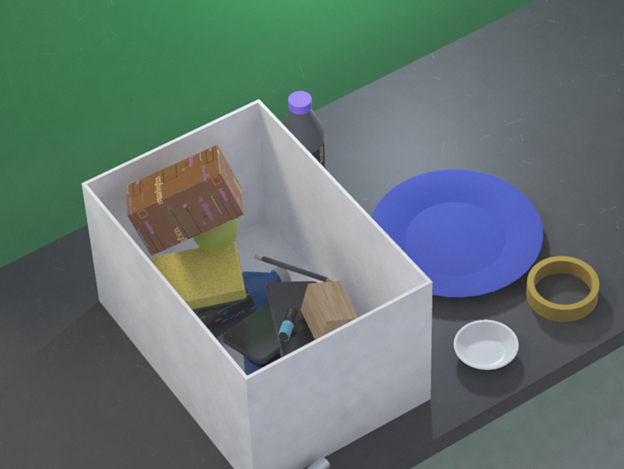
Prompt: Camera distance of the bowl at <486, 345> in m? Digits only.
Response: 2.86

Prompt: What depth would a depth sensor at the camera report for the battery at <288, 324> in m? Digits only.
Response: 2.74

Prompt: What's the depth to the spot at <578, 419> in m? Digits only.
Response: 3.56

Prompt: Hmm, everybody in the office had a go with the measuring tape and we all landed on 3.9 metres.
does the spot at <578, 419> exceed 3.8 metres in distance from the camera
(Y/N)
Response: Y.

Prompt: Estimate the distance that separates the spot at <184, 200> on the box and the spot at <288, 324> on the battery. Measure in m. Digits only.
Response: 0.22

